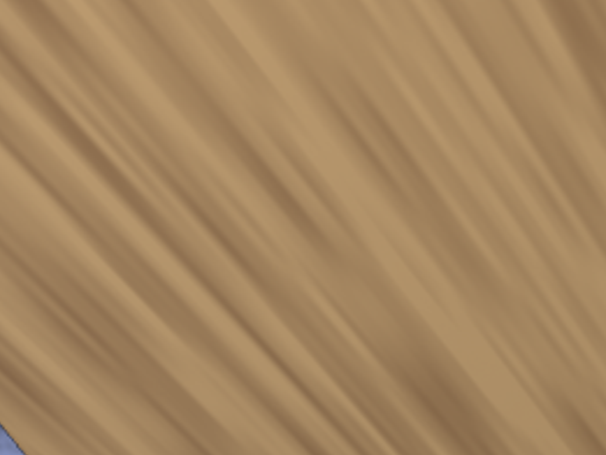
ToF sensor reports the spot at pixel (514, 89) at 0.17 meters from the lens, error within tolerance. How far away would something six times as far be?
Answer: 1.02 meters
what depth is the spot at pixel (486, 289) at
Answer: around 0.19 meters
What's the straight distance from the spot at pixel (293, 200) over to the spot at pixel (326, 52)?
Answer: around 0.03 meters
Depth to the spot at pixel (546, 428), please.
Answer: around 0.21 meters
